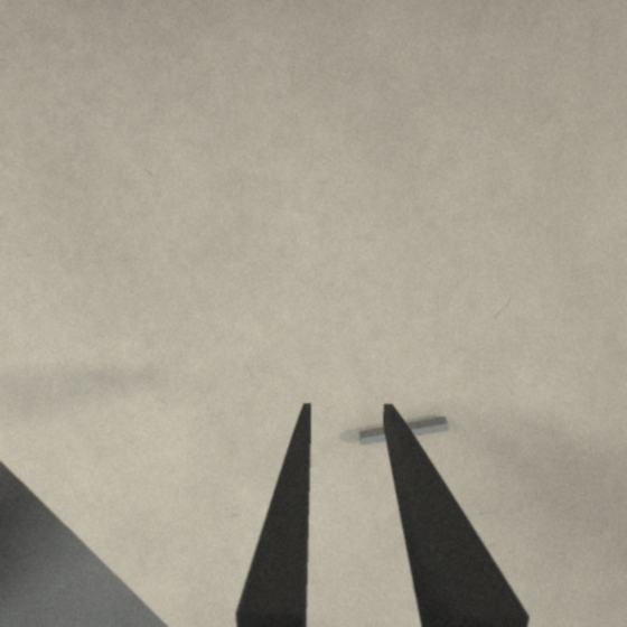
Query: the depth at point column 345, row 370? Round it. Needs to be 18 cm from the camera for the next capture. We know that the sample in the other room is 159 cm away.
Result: 22 cm.
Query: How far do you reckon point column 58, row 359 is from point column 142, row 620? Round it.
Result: 118 cm.
